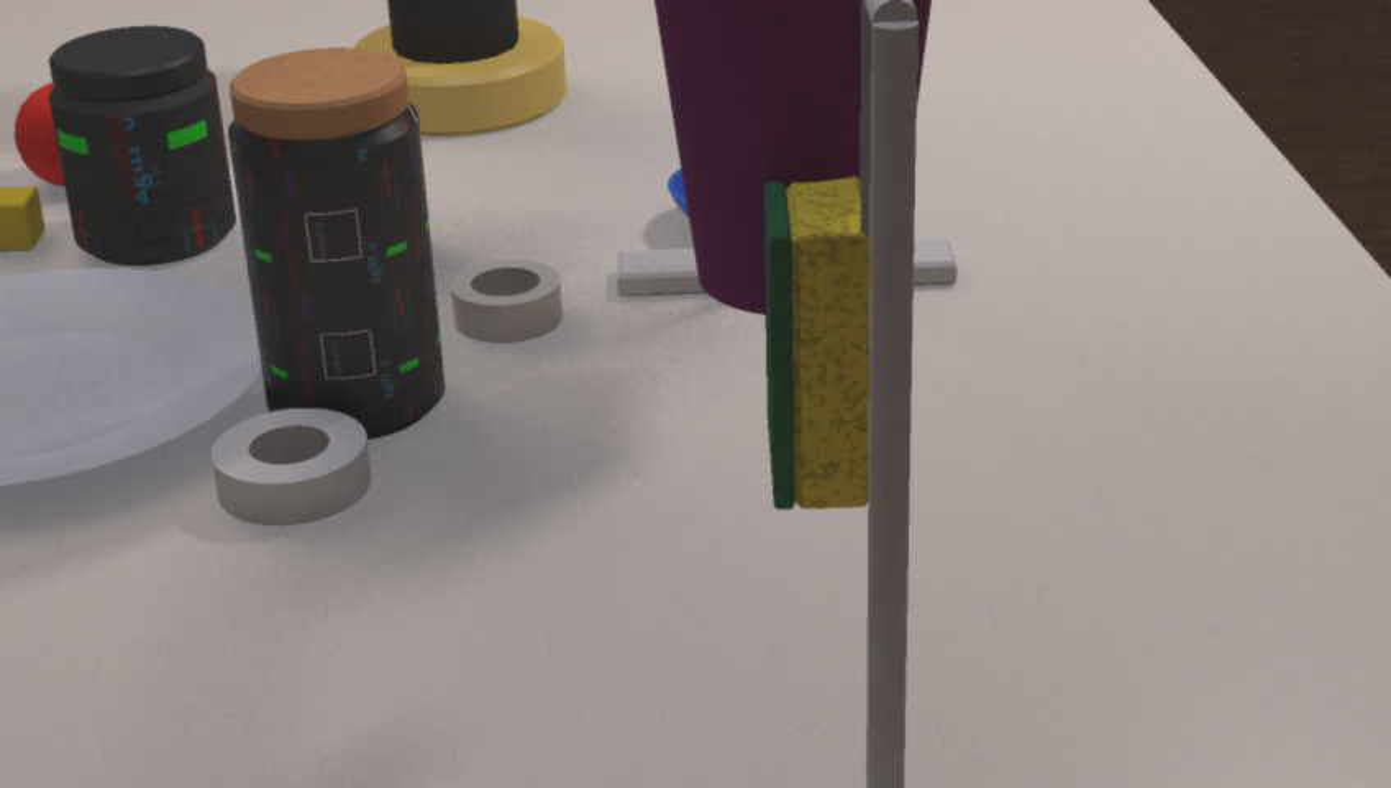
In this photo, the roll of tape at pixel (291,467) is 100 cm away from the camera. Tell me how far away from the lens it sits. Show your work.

Depth ≈ 100.0 cm (given)
So the depth is 100.0 cm.
